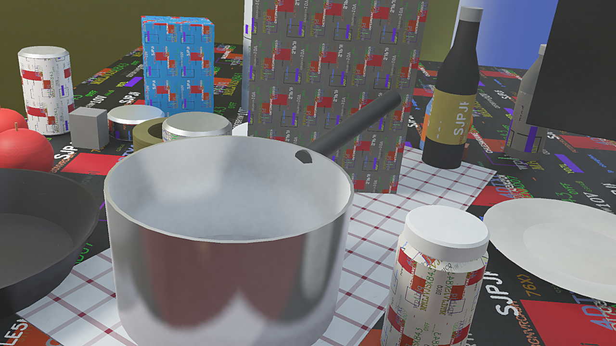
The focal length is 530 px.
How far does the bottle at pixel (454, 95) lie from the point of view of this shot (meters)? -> 0.746
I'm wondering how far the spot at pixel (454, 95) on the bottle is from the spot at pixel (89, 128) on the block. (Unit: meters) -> 0.516
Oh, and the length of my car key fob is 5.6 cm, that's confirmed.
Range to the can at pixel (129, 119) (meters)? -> 0.777
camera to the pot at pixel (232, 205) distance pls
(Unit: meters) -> 0.551
